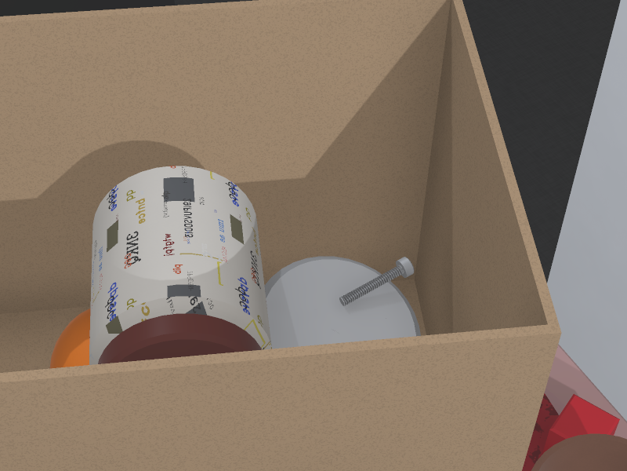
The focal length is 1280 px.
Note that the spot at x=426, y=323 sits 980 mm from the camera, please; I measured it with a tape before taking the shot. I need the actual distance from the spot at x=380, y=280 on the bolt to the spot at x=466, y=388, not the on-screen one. 182 mm
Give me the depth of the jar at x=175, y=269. 731 mm
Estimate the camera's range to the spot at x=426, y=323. 980 mm
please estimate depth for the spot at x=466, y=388 664 mm
